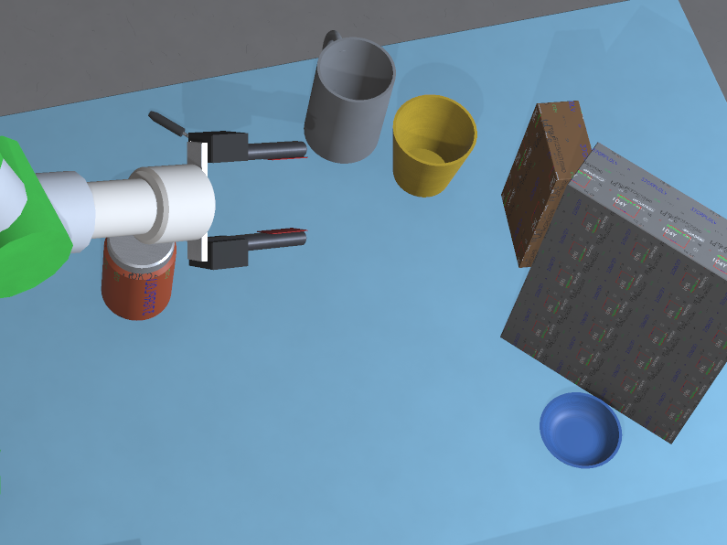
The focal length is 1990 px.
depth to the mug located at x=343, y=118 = 206 centimeters
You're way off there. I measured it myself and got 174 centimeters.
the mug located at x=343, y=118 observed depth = 174 centimeters
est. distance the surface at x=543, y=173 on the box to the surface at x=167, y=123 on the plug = 35 centimeters
